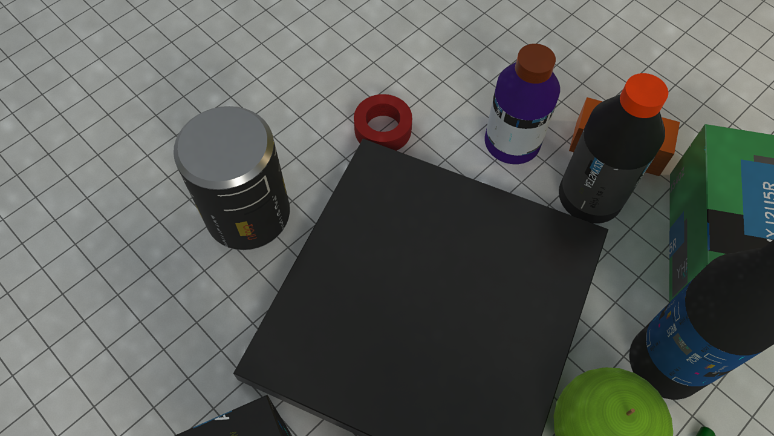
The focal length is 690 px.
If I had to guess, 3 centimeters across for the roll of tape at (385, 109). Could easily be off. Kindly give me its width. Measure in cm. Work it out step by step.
Distance from the camera ≈ 63.0 cm
Edges: (354, 115), (411, 126)
Apparent size = √((411 − 354)² + (126 − 115)²) = 58 px
Real size = distance from the camera × apparent size / focal length = 63.0 × 58 / 690 = 5.3 cm
